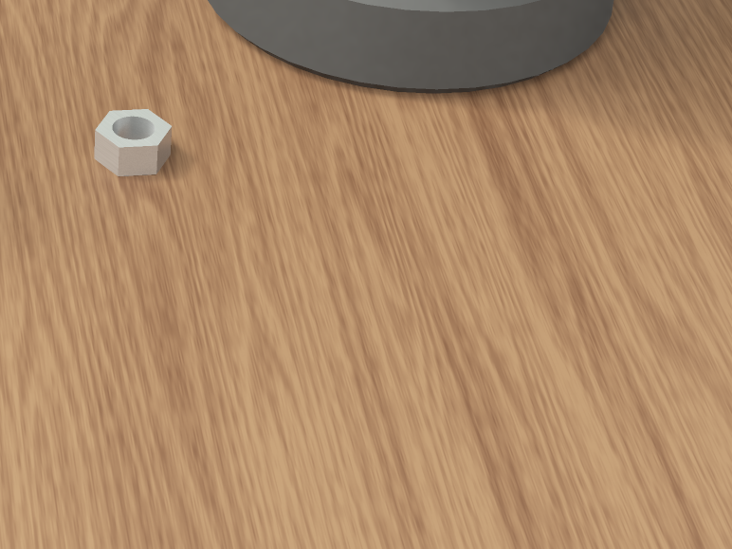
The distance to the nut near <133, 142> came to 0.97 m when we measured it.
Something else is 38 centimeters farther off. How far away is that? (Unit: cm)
That would be 135 centimeters.
